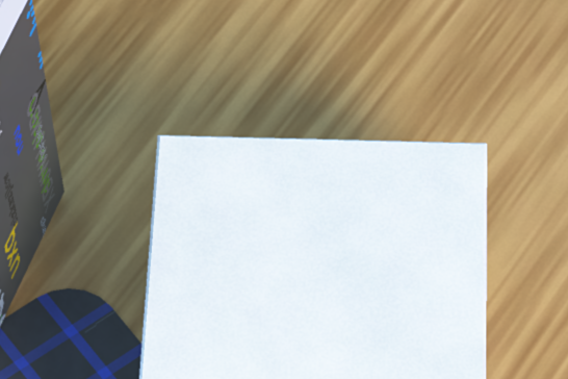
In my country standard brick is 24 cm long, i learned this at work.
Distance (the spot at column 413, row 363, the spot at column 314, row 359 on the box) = 2.6 cm
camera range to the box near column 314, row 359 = 74.5 cm
